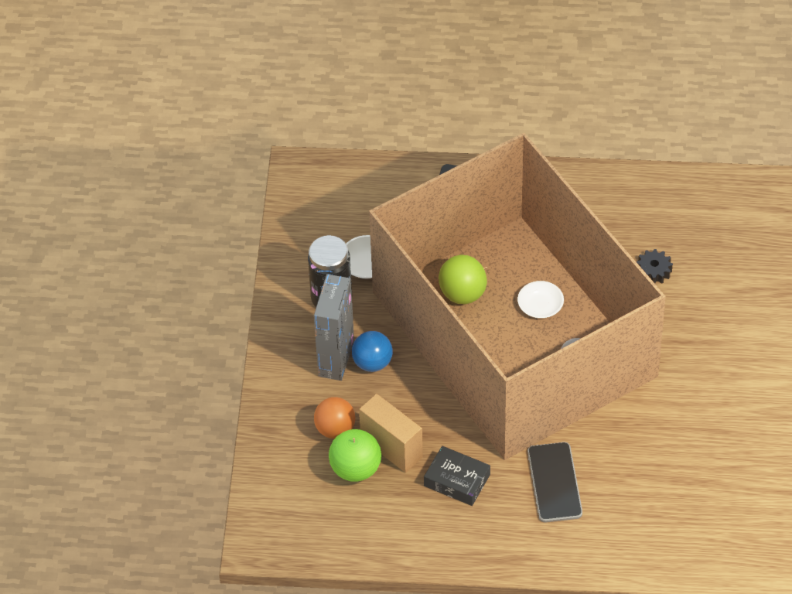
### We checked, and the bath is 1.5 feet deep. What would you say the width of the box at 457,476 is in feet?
0.3

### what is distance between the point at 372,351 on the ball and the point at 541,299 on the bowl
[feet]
1

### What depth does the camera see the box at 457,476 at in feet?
14.7

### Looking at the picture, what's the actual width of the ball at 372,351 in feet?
0.2

